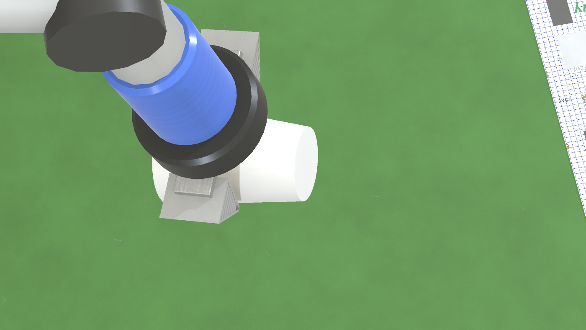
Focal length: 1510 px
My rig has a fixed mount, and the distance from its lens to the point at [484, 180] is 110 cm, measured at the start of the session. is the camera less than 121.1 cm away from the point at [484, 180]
Yep
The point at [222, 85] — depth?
Approximately 75 cm
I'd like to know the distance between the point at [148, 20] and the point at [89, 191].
Approximately 47 cm
